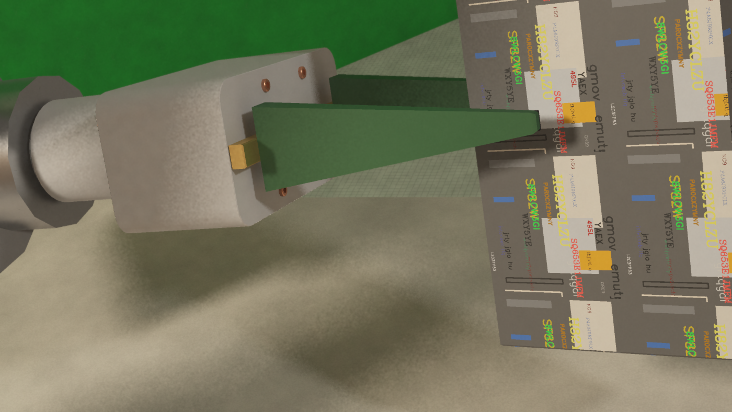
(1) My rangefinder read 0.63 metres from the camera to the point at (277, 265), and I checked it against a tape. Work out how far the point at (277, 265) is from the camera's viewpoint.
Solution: 0.63 metres
